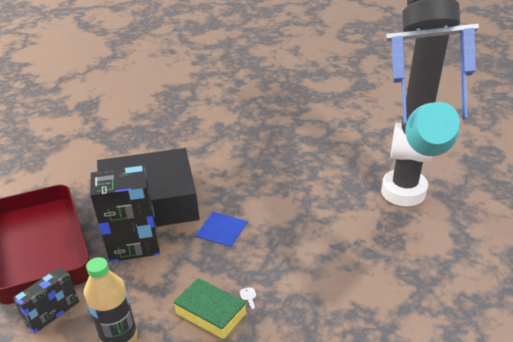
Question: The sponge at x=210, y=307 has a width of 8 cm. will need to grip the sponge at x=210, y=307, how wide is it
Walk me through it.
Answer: Physical size = 8.0 cm (given)
Answer: 8.0 cm
